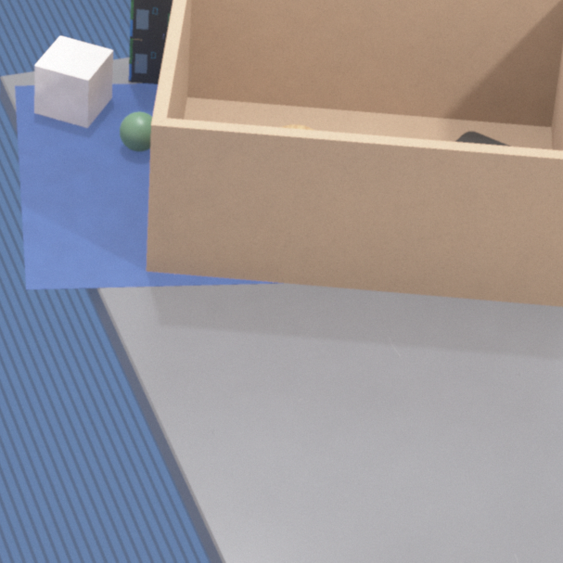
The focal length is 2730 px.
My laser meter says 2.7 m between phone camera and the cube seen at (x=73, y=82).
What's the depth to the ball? 2.7 m.
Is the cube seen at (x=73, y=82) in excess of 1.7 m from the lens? Yes
